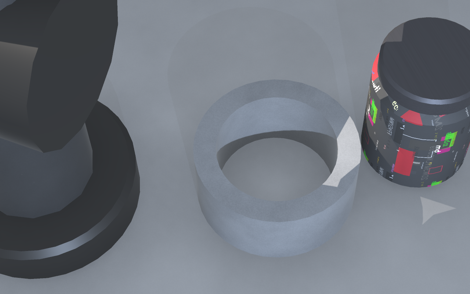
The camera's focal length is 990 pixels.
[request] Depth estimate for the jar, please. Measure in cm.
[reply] 57.2 centimeters
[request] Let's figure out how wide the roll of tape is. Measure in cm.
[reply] 10.1 centimeters
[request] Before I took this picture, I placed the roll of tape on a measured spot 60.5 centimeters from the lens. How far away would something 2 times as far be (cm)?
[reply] 121 centimeters
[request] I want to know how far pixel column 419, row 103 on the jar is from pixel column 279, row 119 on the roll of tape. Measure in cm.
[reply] 10.5 centimeters
